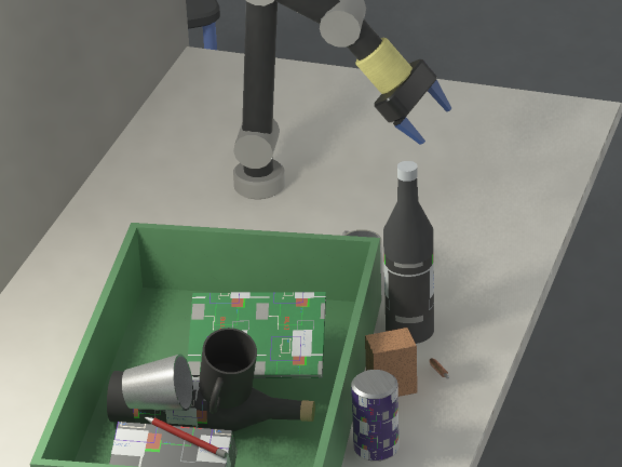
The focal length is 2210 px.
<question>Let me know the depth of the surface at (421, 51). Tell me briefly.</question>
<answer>The distance from the camera to the surface at (421, 51) is 17.9 ft.</answer>
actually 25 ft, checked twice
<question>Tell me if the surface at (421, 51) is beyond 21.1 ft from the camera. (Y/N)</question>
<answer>Y</answer>
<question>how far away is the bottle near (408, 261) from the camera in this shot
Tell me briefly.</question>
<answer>The bottle near (408, 261) has a depth from the camera of 15.3 ft.</answer>
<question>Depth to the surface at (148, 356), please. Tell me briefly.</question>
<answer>The distance between the lens and the surface at (148, 356) is 15.6 ft.</answer>
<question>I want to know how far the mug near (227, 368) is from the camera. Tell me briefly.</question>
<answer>The z-distance from the camera to the mug near (227, 368) is 14.8 ft.</answer>
